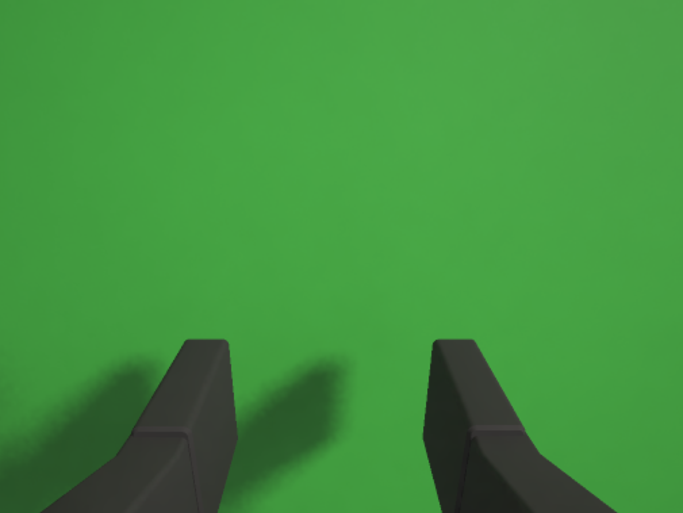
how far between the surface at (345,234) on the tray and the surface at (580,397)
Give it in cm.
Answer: 8.4 centimetres.
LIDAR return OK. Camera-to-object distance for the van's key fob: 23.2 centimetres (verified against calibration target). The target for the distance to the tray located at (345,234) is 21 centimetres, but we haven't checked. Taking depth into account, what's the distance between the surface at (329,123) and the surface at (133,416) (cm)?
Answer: 9.4 centimetres.
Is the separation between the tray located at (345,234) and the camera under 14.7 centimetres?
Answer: Yep.
